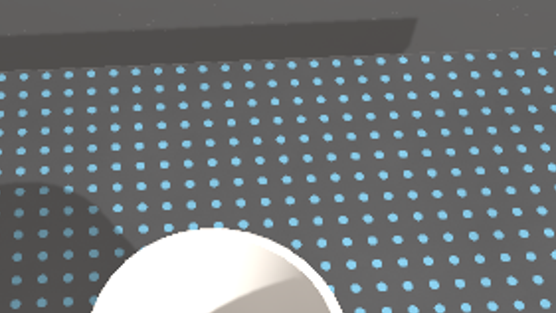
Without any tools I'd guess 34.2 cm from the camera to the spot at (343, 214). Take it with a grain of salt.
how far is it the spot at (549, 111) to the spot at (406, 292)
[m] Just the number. 0.108
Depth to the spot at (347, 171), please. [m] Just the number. 0.412
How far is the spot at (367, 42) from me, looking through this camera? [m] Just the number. 0.784
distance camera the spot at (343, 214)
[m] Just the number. 0.401
